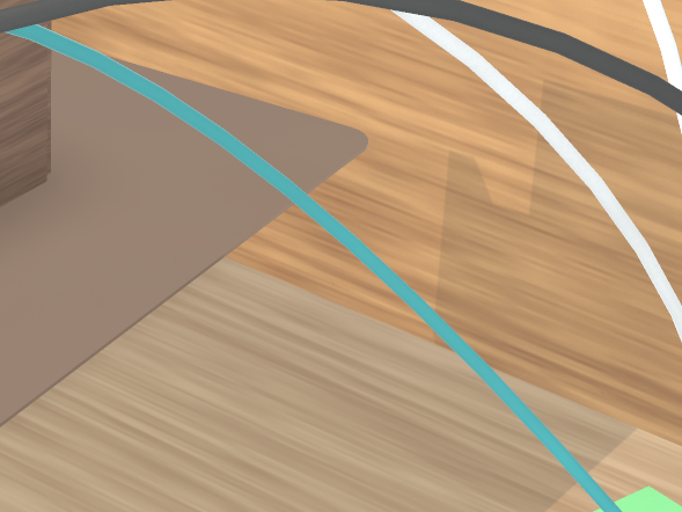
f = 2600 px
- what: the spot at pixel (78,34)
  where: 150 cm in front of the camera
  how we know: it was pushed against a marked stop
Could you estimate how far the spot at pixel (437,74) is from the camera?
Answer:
The camera sees the spot at pixel (437,74) at a depth of 135.3 cm.
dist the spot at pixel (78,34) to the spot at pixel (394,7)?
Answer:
From the spot at pixel (78,34) to the spot at pixel (394,7) it is 105.3 cm.
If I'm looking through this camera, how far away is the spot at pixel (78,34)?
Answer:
Seen from the camera, the spot at pixel (78,34) lies at a depth of 150 cm.
